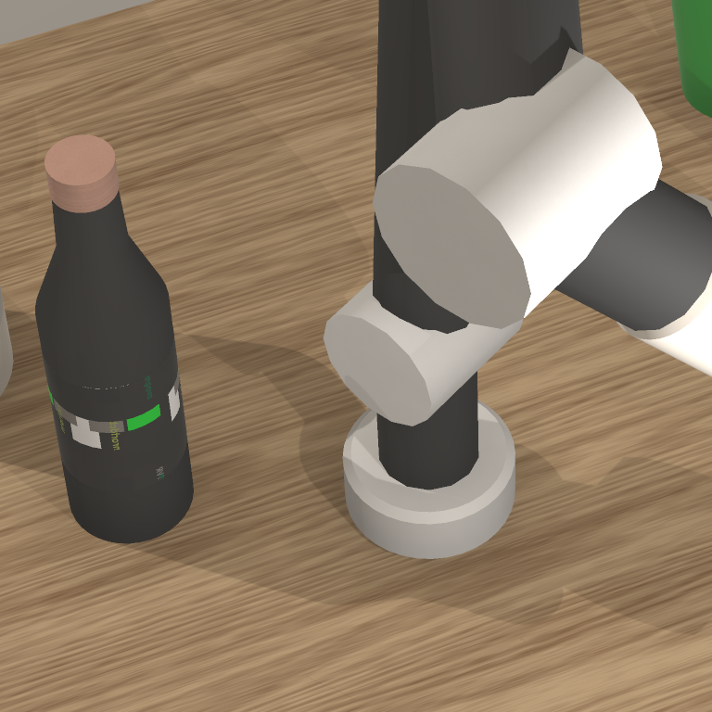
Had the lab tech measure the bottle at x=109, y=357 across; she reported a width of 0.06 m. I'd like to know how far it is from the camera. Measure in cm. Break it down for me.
Real size = 6.0 cm (from the question)
Edges: (42, 349), (172, 328)
Apparent size = sqrt((172 - 42)**2 + (349 - 328)**2) = 132 px
Focal length ~ 3010 px
Depth = focal length * real size / apparent size = 3010 * 6.0 / 132 = 136.8 cm
